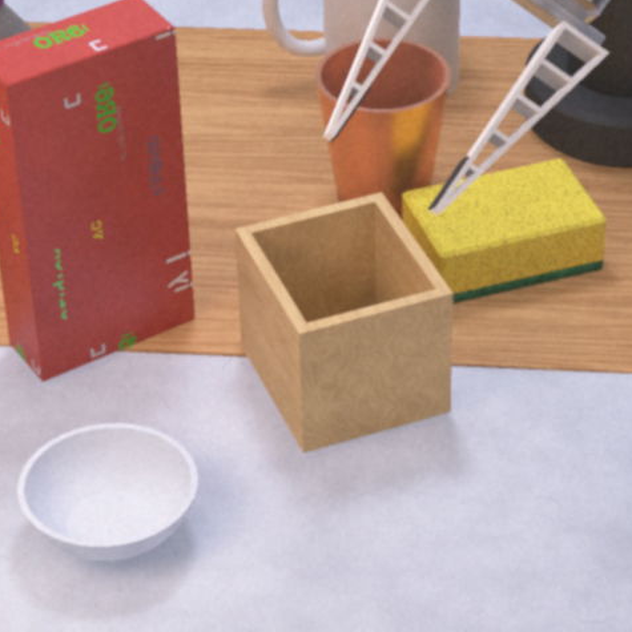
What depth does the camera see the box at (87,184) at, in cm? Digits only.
118.6
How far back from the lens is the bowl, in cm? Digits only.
117.4
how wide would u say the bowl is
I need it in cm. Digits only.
8.4
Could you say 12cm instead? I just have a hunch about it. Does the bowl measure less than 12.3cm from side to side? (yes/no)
Yes
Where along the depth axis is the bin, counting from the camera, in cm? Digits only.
116.7
